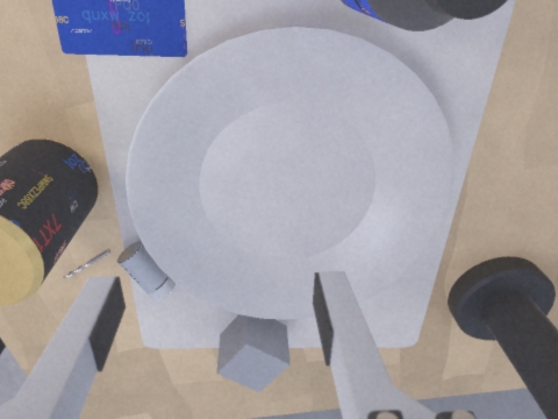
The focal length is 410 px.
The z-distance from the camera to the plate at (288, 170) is 325 millimeters.
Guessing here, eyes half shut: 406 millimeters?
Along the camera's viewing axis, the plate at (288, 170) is 325 millimeters out.
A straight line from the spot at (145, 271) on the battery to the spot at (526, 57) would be 332 millimeters long.
